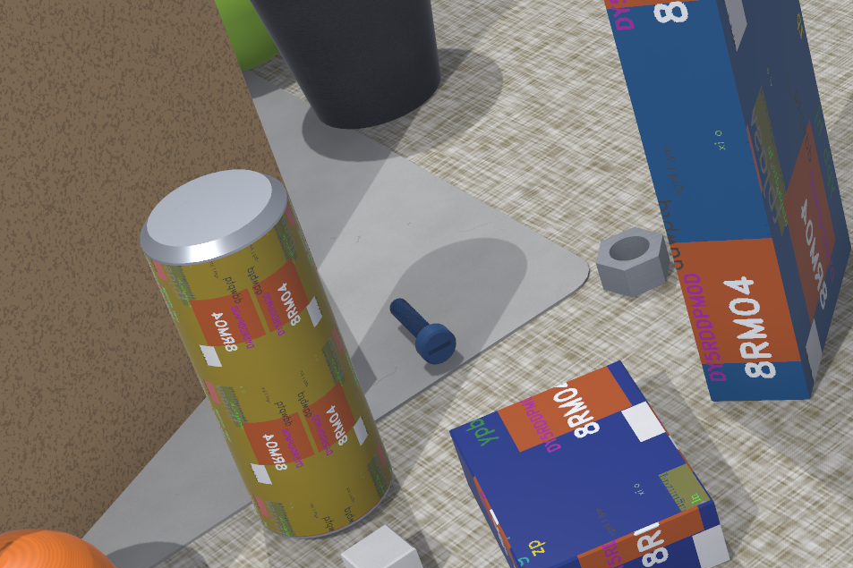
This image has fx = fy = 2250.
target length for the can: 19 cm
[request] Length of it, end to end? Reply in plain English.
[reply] Around 13.9 cm, longest side.
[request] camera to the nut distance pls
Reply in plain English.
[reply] That's 88.6 cm.
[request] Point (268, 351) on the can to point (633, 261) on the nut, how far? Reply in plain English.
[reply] I get 18.2 cm.
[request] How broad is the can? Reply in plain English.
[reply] Probably around 5.2 cm.
